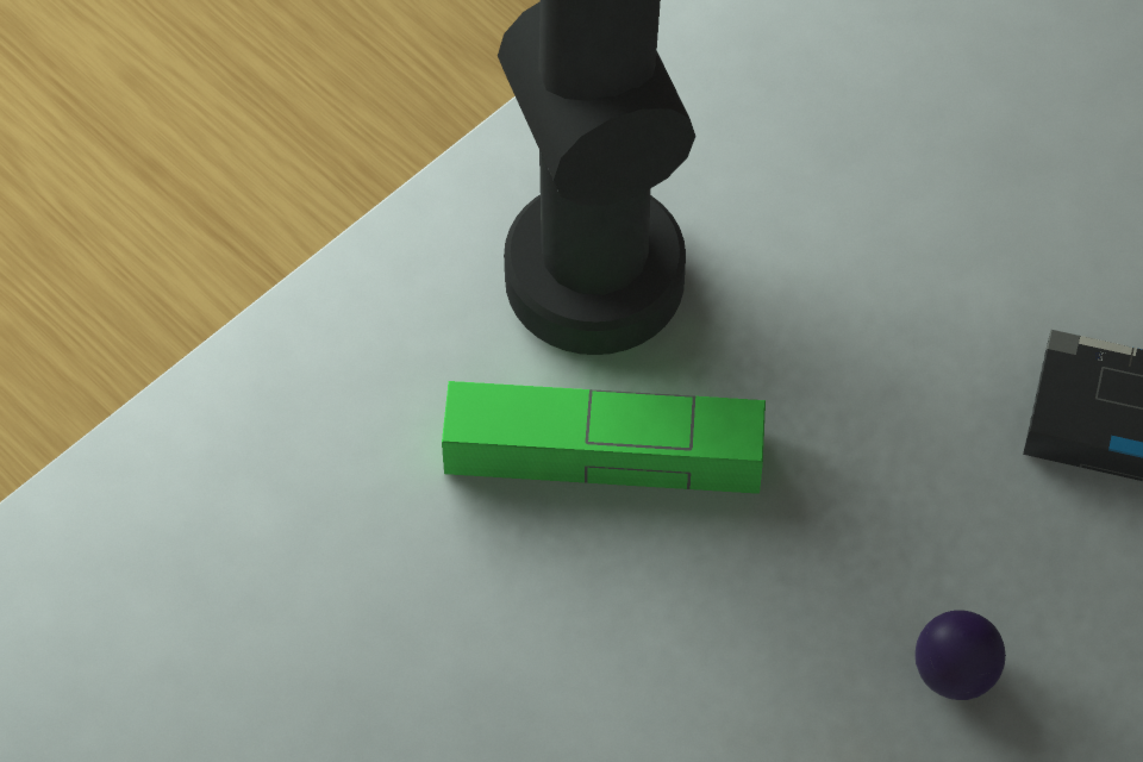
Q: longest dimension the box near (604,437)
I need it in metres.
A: 0.18 metres
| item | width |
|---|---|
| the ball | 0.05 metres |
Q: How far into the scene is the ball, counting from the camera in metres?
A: 1.7 metres
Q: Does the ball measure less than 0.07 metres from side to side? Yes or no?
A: yes
